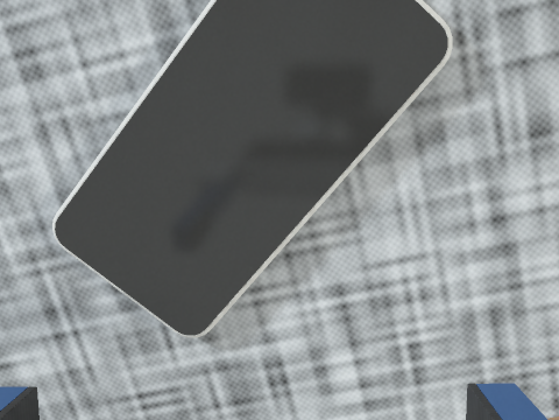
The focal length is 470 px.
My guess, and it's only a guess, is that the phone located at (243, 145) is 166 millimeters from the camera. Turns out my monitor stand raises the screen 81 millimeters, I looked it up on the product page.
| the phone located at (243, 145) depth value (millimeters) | 171 |
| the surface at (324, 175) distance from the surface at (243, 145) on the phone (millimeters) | 31 |
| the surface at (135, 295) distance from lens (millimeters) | 190 |
